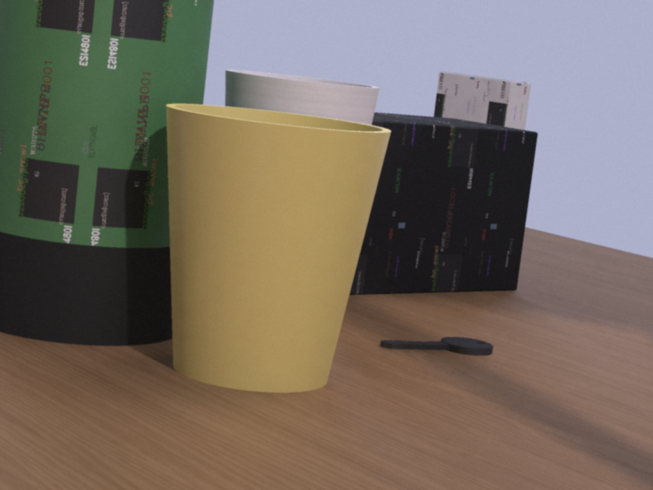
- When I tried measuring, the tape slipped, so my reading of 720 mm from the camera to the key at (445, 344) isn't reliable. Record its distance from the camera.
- 675 mm
